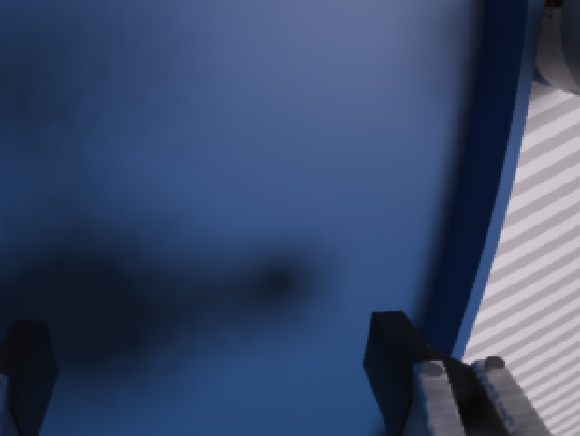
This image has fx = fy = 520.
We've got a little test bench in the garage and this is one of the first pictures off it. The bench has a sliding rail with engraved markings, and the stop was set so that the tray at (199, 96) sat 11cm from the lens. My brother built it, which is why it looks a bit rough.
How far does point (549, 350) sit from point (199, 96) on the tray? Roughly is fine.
14cm
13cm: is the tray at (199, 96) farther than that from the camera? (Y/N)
N
